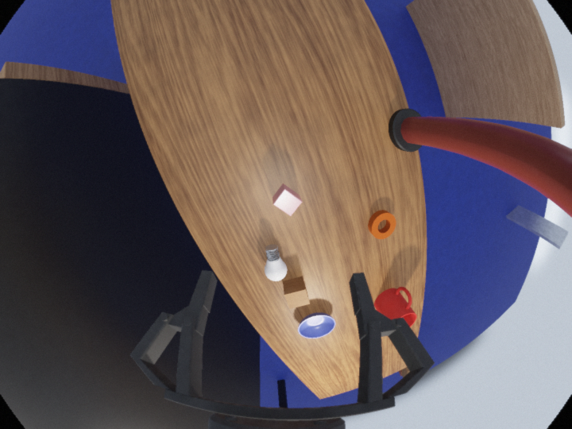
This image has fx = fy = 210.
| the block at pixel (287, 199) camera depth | 35.1 cm |
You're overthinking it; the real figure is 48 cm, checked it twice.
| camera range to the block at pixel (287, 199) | 48 cm |
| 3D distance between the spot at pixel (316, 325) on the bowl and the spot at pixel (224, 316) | 96.7 cm |
